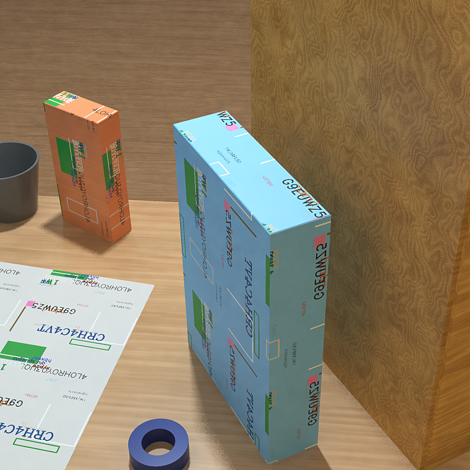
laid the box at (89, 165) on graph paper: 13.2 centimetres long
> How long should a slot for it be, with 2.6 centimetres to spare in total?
15.8 centimetres
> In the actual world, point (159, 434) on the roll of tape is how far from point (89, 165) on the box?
25.8 centimetres
